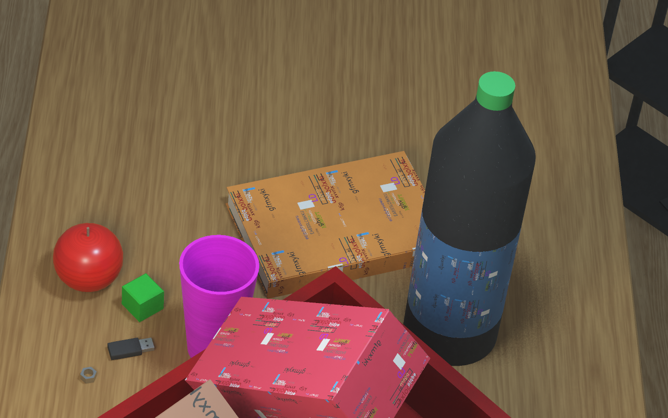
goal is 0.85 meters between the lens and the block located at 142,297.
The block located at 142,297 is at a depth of 1.86 meters.
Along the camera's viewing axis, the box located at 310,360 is 1.62 meters out.
